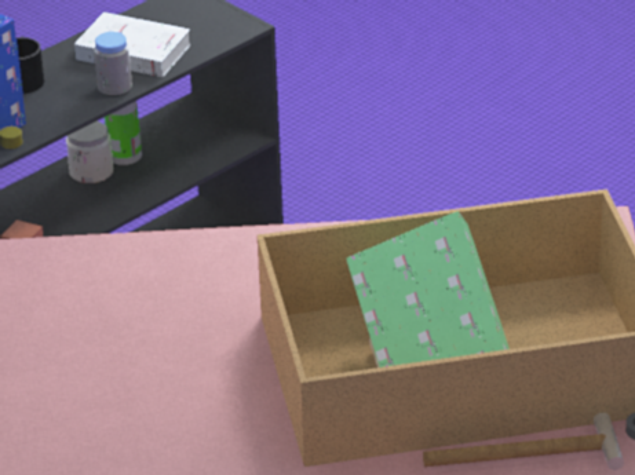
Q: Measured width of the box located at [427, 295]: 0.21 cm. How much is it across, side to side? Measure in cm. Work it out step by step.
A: 0.21 cm can't be right, so I'll go by the picture.
Depth ≈ 402.8 cm
Endpoints: (365, 319), (485, 279)
Apparent size = √((485 - 365)² + (319 - 279)²) = 126 px
Focal length ≈ 2520 px
Actual size = depth · apparent size / focal length = 402.8 · 126 / 2520 = 20.1 cm
